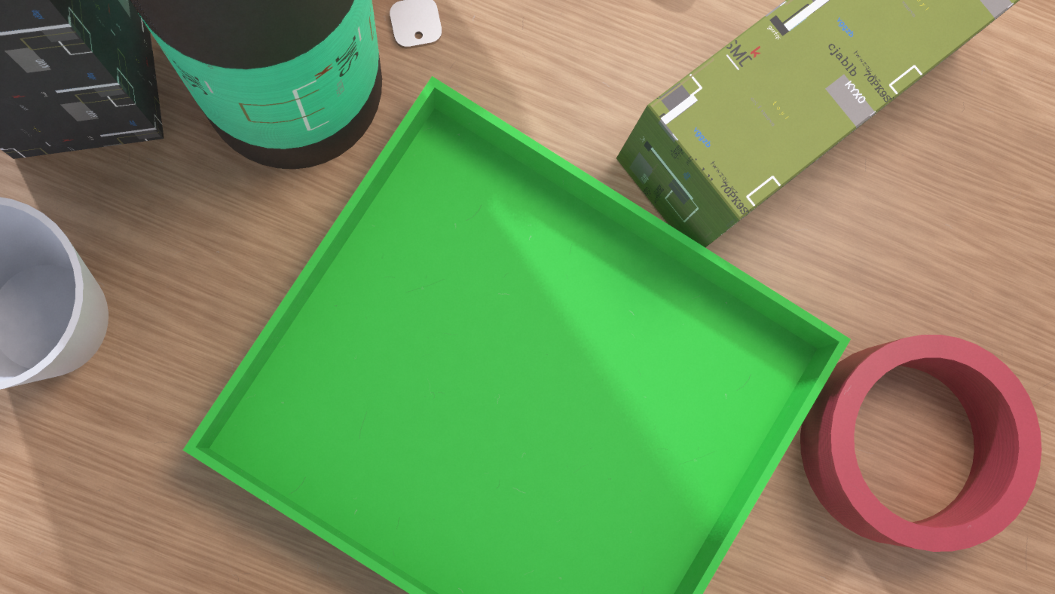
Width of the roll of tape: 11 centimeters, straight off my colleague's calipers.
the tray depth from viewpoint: 62.1 centimeters
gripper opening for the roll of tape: 11 centimeters
